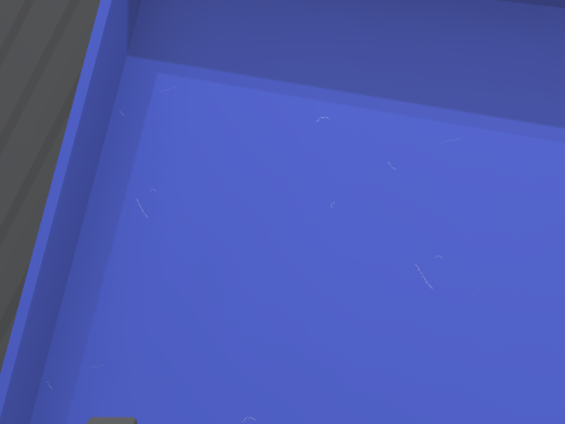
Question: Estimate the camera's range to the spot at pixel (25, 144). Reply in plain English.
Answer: In camera coordinates, the spot at pixel (25, 144) has a depth of 29.7 cm.

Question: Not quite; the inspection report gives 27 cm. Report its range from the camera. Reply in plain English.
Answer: In camera coordinates, the spot at pixel (25, 144) has a depth of 27 cm.

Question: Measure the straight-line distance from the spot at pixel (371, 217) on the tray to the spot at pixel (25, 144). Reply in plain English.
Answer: From the spot at pixel (371, 217) on the tray to the spot at pixel (25, 144) it is 15 cm.

